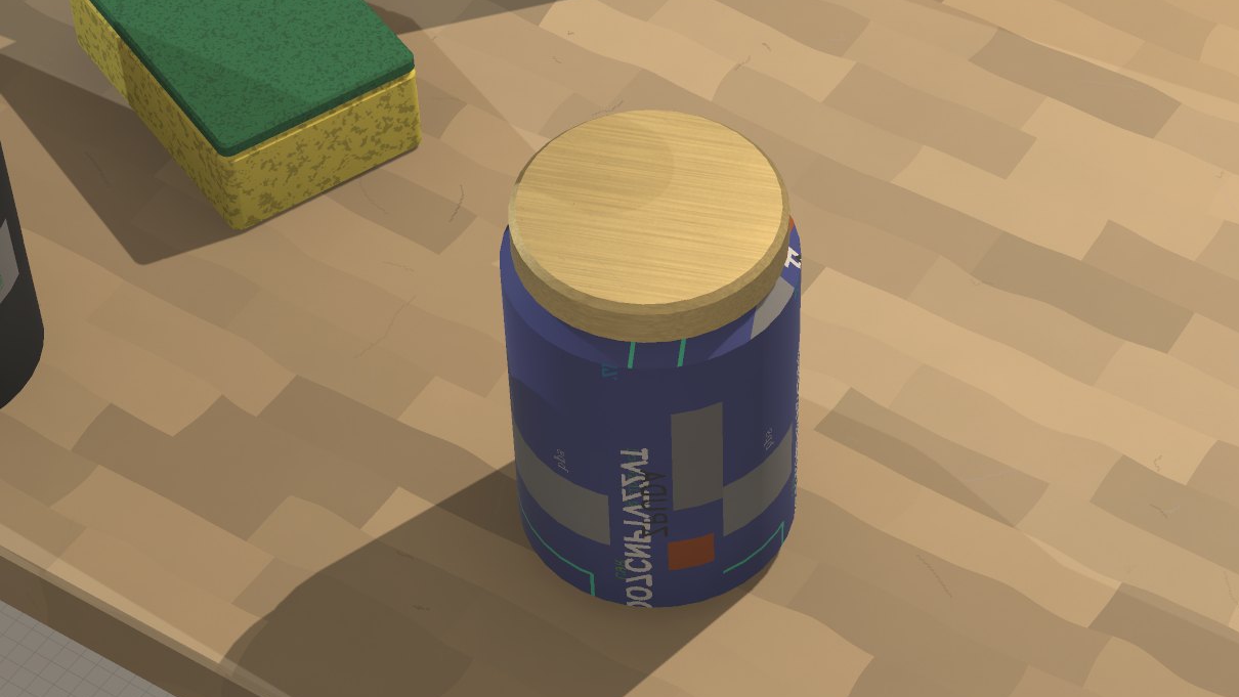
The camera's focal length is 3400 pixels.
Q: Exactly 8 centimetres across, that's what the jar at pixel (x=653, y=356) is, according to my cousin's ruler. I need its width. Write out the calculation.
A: Real span: about 8.0 cm (your figure)
No estimate is needed, so the answer is 8.0 cm.
